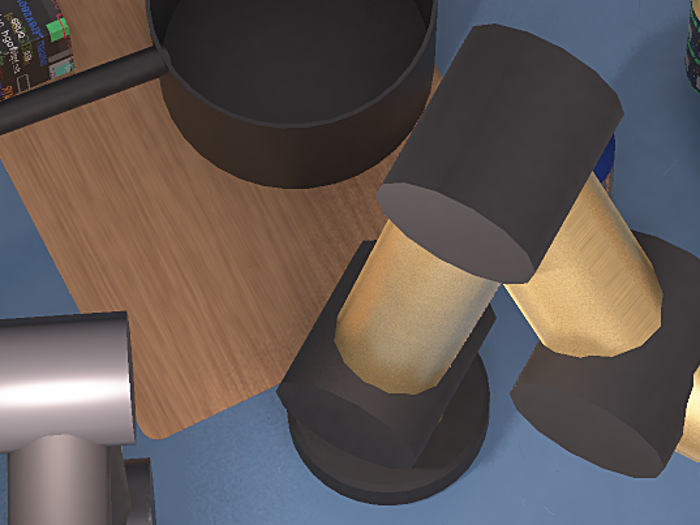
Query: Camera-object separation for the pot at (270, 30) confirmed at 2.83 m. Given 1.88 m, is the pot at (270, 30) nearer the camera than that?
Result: No
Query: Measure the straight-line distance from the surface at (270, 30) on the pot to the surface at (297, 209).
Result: 0.1 m
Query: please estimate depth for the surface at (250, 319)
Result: 2.77 m
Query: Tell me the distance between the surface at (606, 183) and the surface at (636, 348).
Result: 0.32 m
